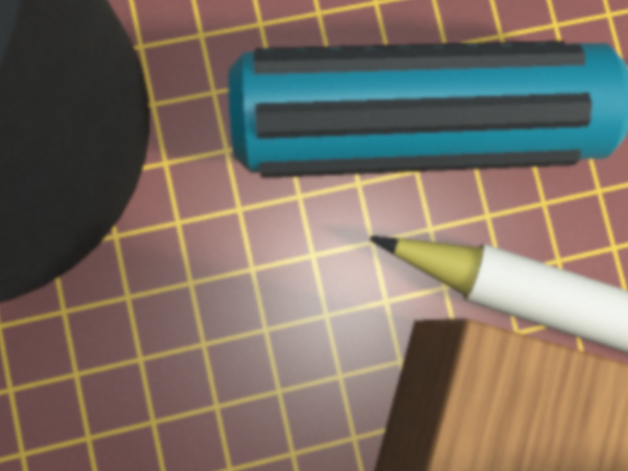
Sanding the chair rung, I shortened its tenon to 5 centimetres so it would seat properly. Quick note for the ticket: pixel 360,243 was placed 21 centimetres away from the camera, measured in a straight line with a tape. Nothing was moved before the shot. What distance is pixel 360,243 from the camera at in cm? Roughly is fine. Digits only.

21

